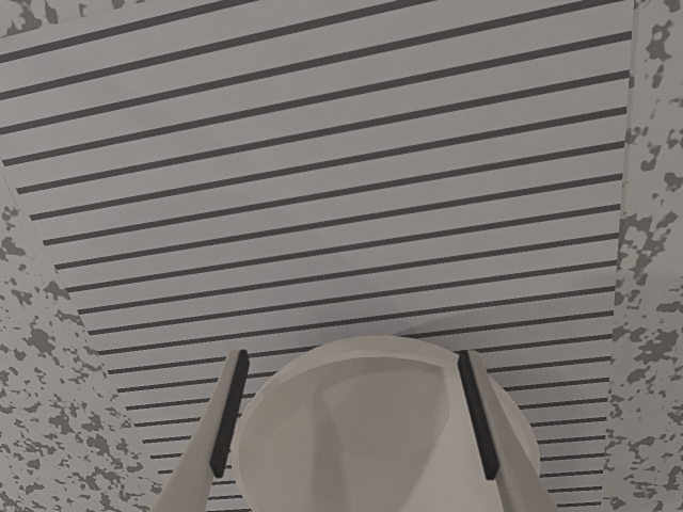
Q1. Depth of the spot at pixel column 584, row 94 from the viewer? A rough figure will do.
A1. 0.14 m.

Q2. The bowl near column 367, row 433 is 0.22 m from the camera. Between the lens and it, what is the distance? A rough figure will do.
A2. From what you told me, 0.22 m.

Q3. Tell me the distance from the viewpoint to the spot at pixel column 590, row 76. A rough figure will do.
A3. The depth is 0.15 m.

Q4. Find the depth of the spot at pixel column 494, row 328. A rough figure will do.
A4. That's 0.19 m.

